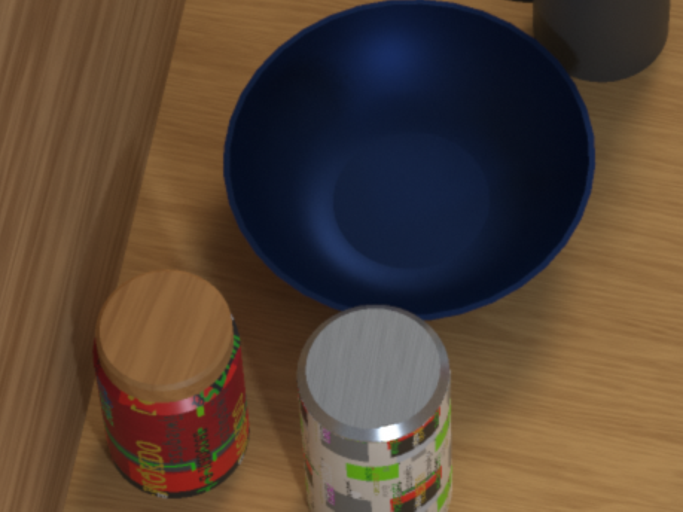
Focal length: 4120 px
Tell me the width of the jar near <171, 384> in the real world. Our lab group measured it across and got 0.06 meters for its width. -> 0.06 meters
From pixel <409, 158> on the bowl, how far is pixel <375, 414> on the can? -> 0.22 meters
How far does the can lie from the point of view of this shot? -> 1.69 meters
